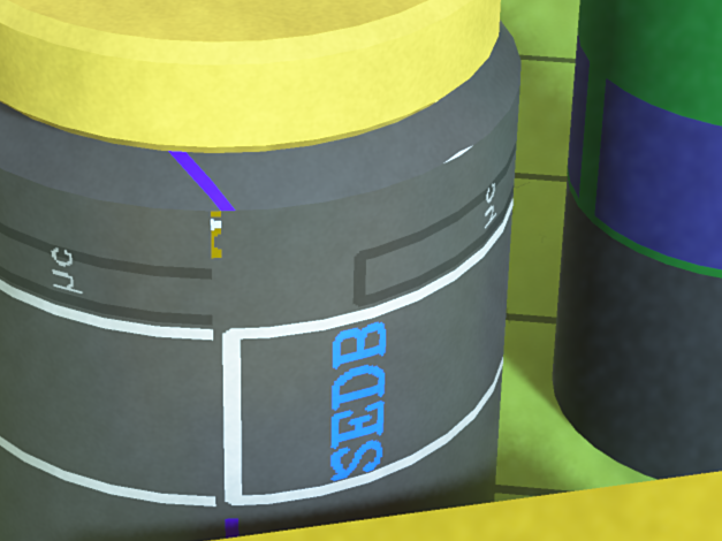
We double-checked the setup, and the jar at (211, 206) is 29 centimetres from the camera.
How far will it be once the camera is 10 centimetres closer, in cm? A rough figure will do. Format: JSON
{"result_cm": 19}

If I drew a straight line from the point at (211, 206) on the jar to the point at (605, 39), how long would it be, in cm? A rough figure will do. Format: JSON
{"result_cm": 9}

